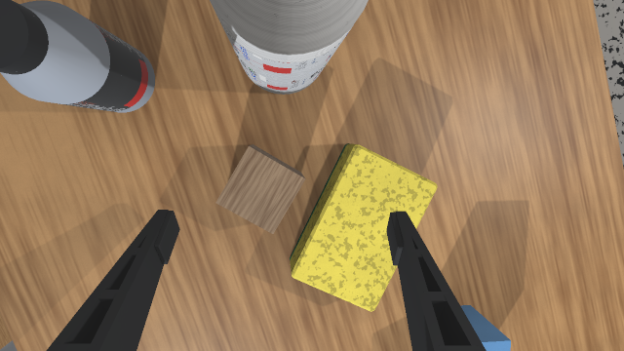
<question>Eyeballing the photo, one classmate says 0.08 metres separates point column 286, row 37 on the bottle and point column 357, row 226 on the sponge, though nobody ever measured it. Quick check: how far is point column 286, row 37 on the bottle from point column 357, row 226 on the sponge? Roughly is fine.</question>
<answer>0.16 metres</answer>
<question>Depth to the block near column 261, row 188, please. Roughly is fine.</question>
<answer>0.24 metres</answer>
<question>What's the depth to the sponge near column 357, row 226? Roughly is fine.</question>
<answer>0.26 metres</answer>
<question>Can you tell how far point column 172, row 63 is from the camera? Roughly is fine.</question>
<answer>0.27 metres</answer>
